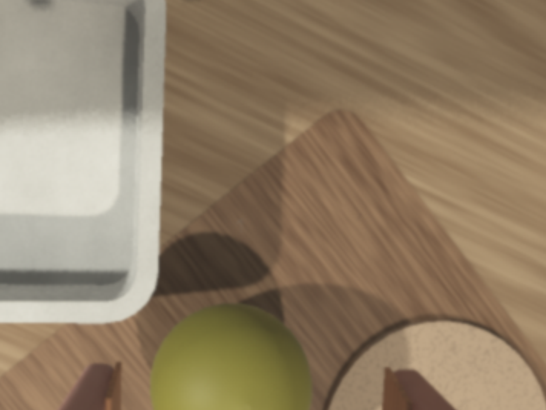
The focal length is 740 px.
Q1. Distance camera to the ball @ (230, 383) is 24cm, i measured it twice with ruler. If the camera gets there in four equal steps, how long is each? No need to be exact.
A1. 6cm

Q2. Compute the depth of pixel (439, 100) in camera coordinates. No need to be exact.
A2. 32cm

